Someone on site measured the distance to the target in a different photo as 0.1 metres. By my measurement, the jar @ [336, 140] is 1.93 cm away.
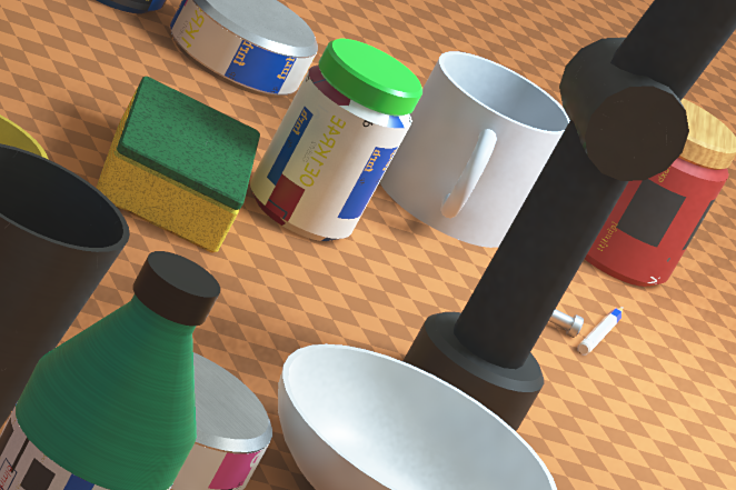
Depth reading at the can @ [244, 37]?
Approximately 2.09 metres
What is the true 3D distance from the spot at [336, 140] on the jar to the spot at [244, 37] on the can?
Approximately 0.18 metres
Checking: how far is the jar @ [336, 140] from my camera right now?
1.93 cm can't be right. It looks like about 1.93 metres.
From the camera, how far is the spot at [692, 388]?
Approximately 2.03 metres
